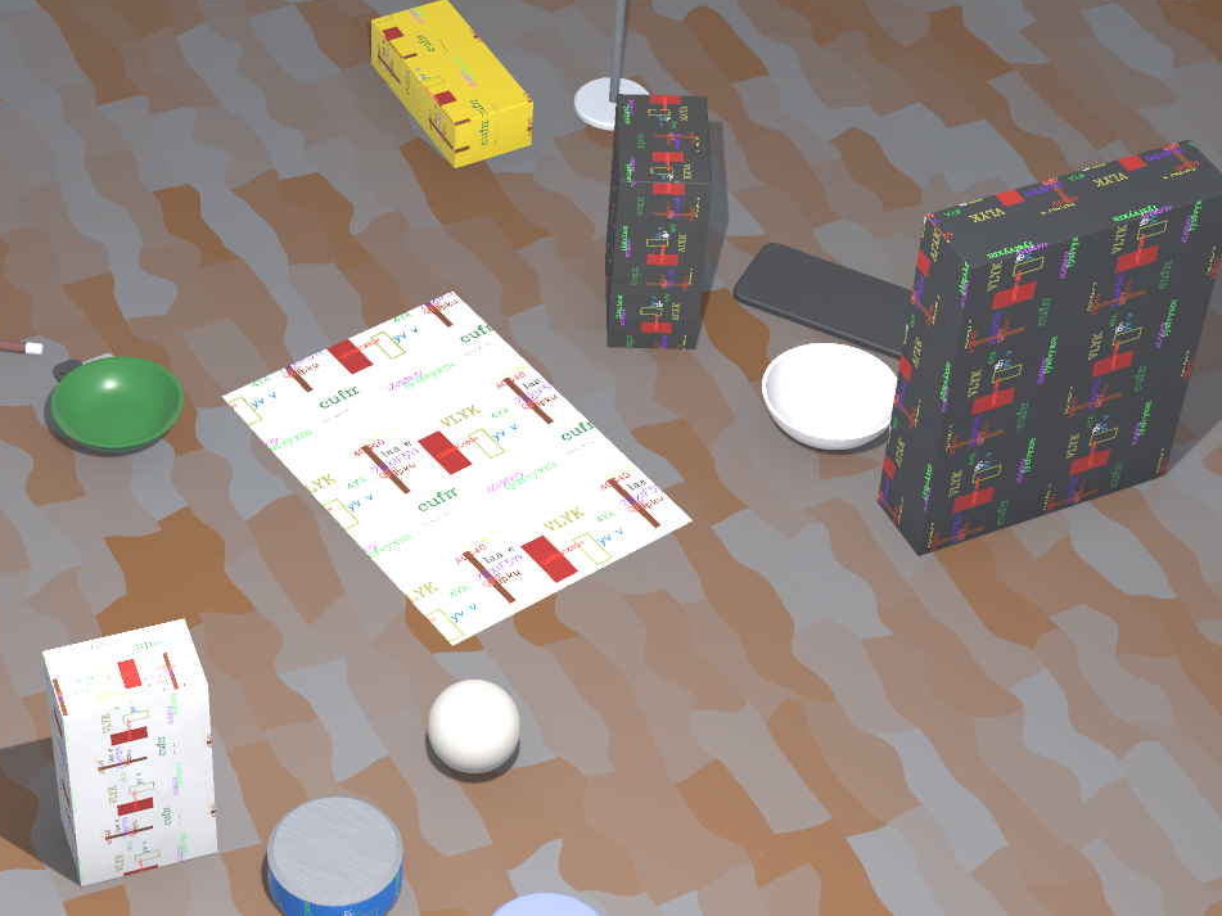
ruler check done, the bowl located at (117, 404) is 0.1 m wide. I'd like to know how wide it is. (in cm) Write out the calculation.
Physical size ≈ 10.0 cm (your figure)
Answer: 10.0 cm
